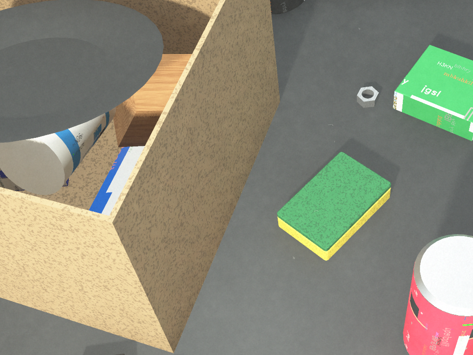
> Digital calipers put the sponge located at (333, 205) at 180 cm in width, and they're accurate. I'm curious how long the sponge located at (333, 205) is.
10 cm
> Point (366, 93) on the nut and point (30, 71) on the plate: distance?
35 cm
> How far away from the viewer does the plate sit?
66 cm
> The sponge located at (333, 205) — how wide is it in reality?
It looks closer to 6 cm, so I'd double-check that 180 cm.
